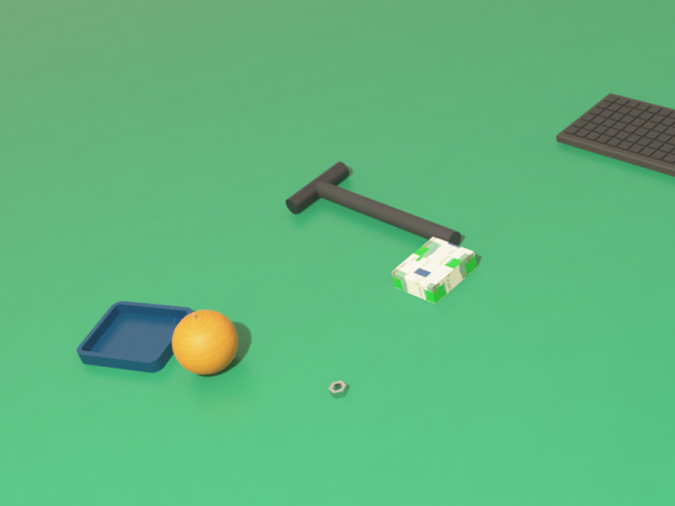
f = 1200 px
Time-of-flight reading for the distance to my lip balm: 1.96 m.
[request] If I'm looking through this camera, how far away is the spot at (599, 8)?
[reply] Around 2.08 m.
